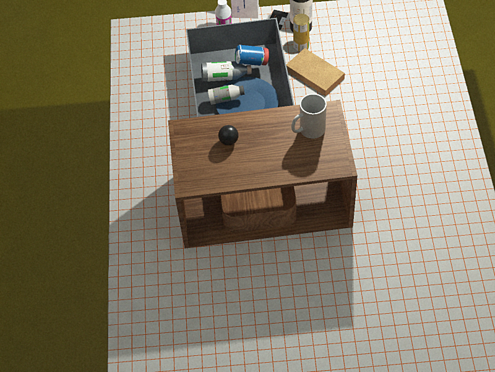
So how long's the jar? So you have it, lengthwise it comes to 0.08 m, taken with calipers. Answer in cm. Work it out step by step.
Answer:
Real span = 8.0 cm (as stated)
So the length is 8.0 cm.
